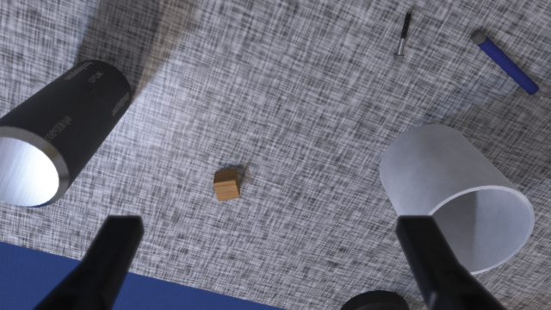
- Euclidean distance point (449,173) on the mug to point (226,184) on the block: 7.4 in
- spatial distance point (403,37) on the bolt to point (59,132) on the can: 10.1 in
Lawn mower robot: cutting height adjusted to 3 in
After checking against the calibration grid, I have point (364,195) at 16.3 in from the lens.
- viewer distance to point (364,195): 16.3 in
